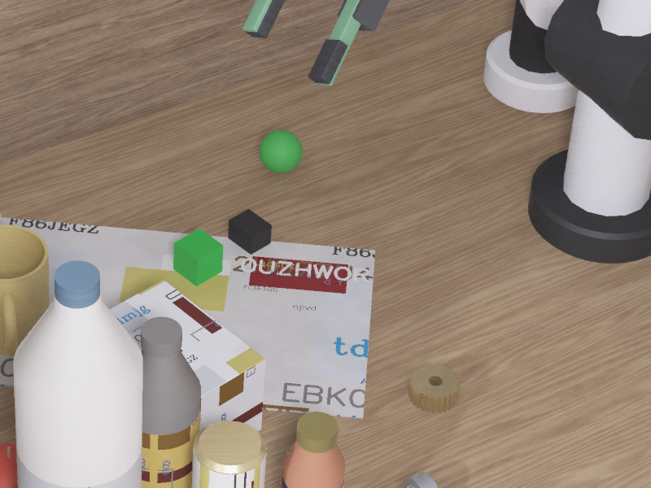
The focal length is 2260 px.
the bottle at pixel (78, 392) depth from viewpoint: 151cm
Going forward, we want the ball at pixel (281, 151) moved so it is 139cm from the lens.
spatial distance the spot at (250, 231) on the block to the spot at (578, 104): 31cm
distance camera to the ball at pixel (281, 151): 206cm
